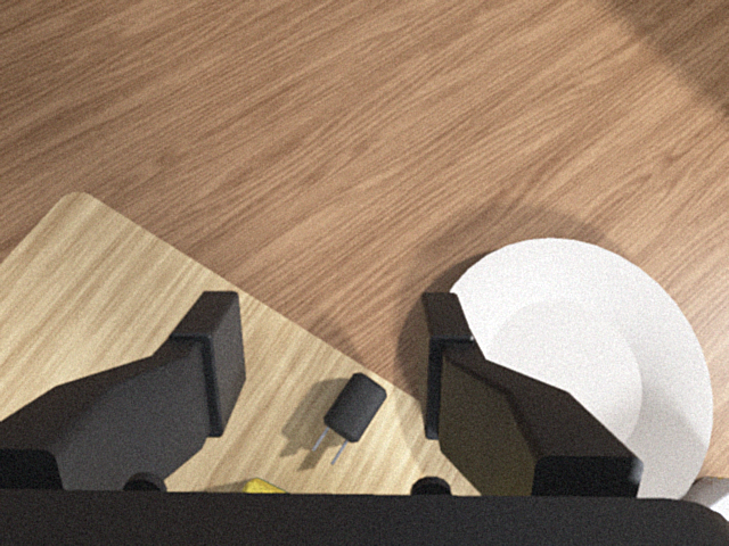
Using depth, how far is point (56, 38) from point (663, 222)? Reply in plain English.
Between point (56, 38) and point (663, 222), the distance is 44.2 cm.

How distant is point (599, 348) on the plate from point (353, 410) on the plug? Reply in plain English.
The Euclidean distance from point (353, 410) on the plug to point (599, 348) on the plate measures 16.4 cm.

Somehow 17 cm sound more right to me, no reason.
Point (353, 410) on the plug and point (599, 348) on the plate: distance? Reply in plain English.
A string stretched from point (353, 410) on the plug to point (599, 348) on the plate would measure 16.4 cm.

